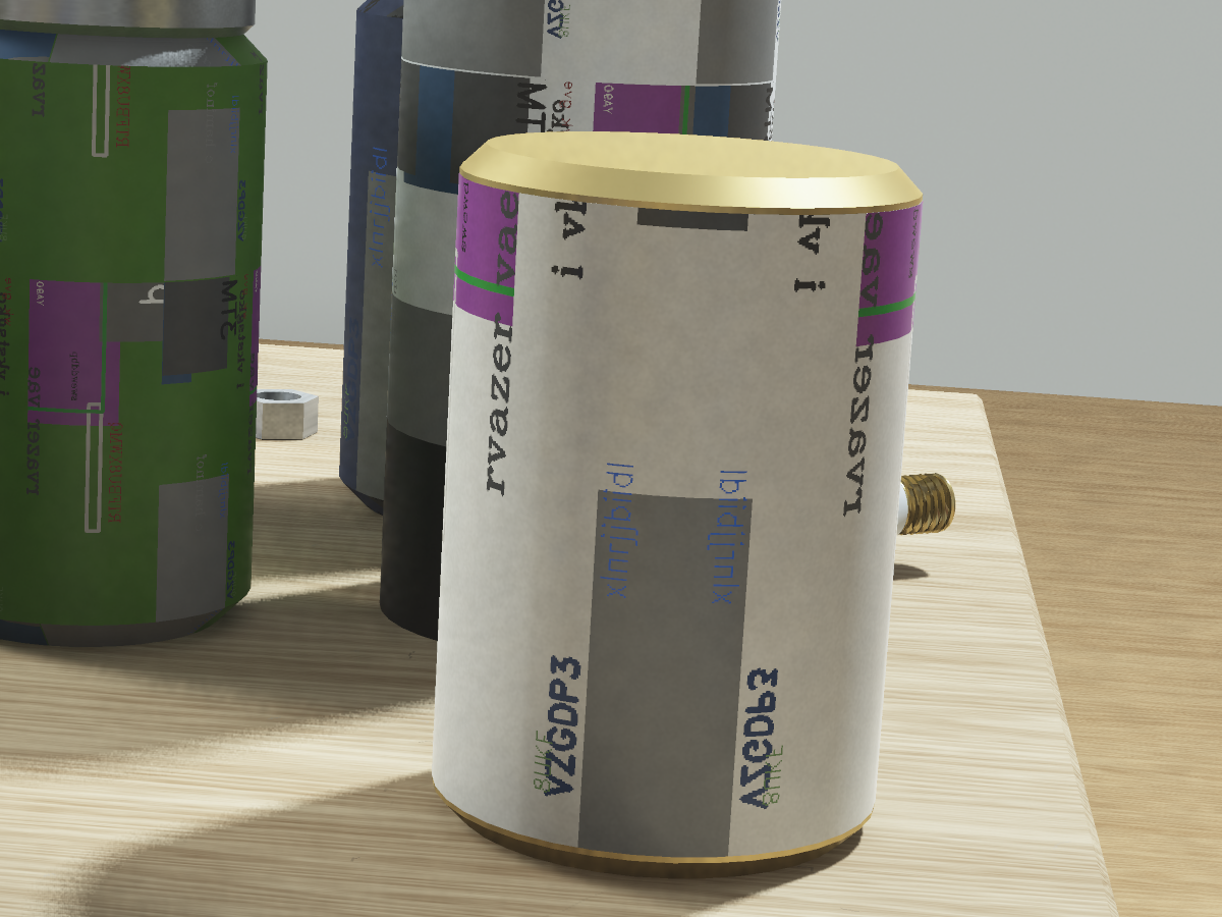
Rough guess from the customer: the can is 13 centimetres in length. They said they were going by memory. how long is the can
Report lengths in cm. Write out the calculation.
Depth ≈ 45.2 cm
Endpoints: (650, 876), (693, 135)
Span in pixels = √((693 − 650)² + (876 − 135)²) = 742 px
Focal length ≈ 2810 px
Real span = depth × span in pixels ÷ focal length = 45.2 × 742 ÷ 2810 = 11.9 cm
